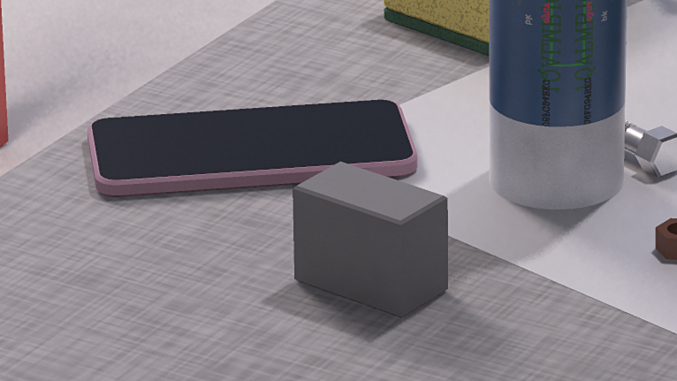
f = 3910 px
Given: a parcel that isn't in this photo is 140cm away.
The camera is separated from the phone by 175cm.
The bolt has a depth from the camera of 174cm.
